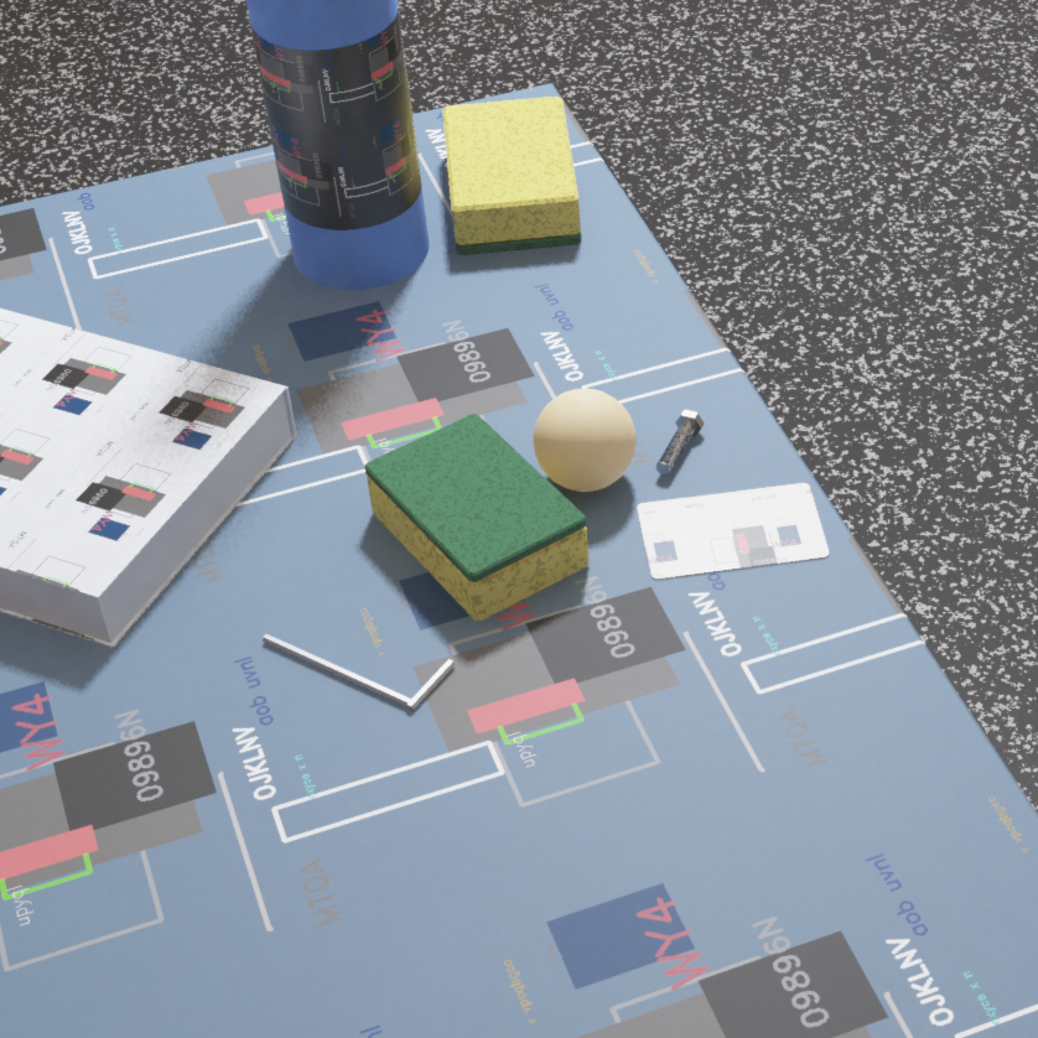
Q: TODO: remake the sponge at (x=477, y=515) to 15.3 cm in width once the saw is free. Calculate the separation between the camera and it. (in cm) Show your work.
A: True size: about 7.0 cm
Opposite edges: (423, 565), (530, 464)
Size in the image = sqrt((530 - 423)^2 + (565 - 464)^2) = 147 px
Focal length: about 2210 px
Distance from the camera = focal length * true size / size in the image = 2210 * 7.0 / 147 = 105.2 cm
